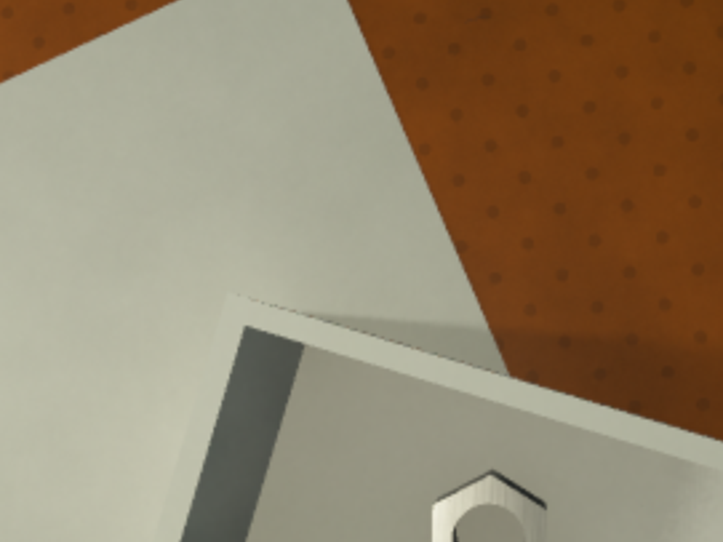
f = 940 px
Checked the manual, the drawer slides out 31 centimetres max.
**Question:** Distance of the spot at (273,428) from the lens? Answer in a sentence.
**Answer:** The spot at (273,428) sits 33.6 centimetres from the camera.

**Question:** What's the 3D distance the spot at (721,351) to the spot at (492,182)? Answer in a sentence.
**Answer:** The direct distance between the spot at (721,351) and the spot at (492,182) works out to 10.2 centimetres.

